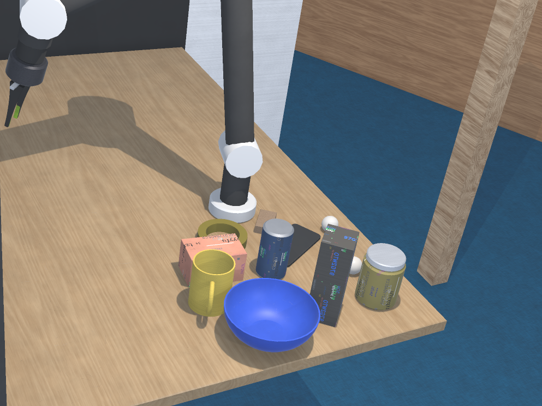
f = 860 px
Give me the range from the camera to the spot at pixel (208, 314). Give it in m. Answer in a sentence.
In camera coordinates, the spot at pixel (208, 314) has a depth of 1.68 m.
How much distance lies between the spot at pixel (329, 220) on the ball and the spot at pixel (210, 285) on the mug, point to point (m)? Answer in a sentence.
Going straight from the spot at pixel (329, 220) on the ball to the spot at pixel (210, 285) on the mug covers 0.45 m.
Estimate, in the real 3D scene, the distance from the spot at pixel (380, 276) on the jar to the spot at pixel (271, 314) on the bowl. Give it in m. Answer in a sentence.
A string stretched from the spot at pixel (380, 276) on the jar to the spot at pixel (271, 314) on the bowl would measure 0.24 m.
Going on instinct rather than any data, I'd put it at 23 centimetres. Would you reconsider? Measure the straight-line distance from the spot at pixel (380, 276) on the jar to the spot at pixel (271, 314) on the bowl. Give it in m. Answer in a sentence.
From the spot at pixel (380, 276) on the jar to the spot at pixel (271, 314) on the bowl it is 0.24 m.
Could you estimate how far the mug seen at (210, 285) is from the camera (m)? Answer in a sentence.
The mug seen at (210, 285) has a depth from the camera of 1.66 m.
